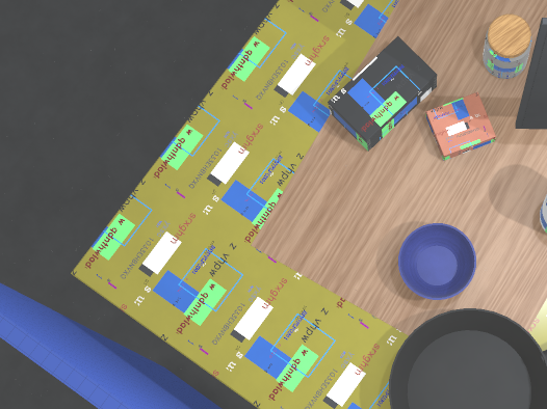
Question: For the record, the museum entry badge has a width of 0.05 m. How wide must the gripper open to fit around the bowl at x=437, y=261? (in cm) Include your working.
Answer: Depth ≈ 178.5 cm
Opposite edges: (398, 261), (475, 261)
Apparent size = 475 − 398 = 77 px
Focal length ≈ 1190 px
True size = depth × apparent size ÷ focal length = 178.5 × 77 ÷ 1190 = 11.6 cm
